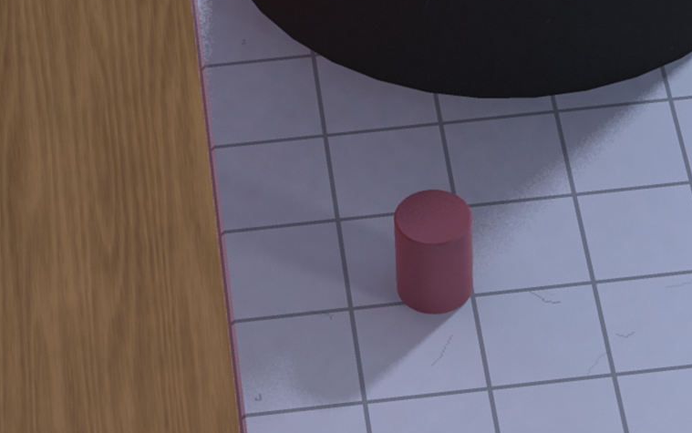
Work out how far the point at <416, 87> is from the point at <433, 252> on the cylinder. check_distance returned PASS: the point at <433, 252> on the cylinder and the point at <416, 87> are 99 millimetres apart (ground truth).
99 millimetres
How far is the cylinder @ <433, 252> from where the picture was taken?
~942 millimetres
